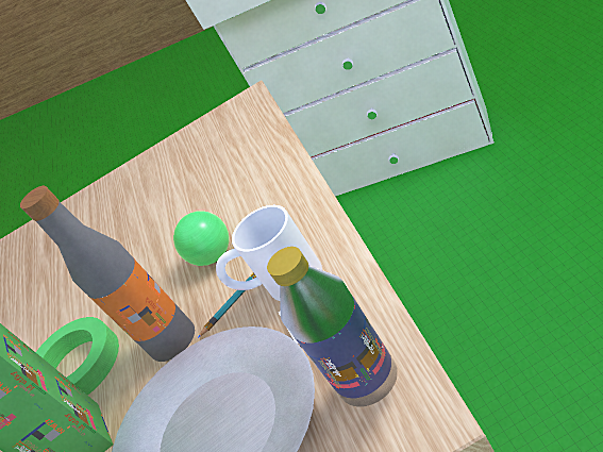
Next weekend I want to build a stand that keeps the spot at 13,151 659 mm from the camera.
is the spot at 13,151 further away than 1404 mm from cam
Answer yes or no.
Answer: Yes.
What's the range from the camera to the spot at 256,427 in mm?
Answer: 665
